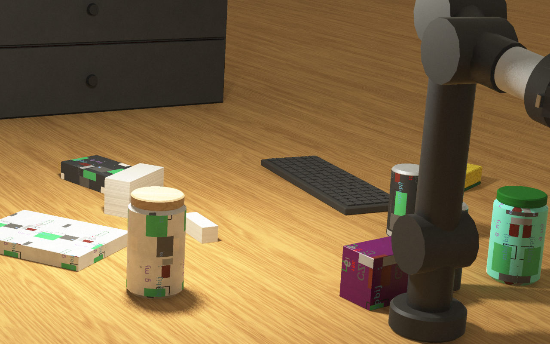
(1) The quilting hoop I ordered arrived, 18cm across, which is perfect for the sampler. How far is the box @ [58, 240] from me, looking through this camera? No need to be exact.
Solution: 175cm
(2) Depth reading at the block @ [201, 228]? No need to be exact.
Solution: 184cm
